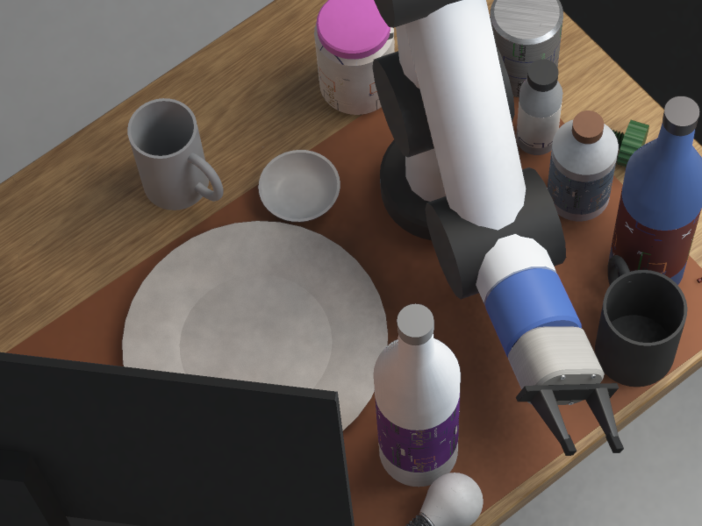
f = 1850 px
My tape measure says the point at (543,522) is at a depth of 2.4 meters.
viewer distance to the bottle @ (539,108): 1.77 meters
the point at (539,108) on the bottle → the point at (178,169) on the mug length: 0.35 meters
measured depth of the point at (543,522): 2.4 meters
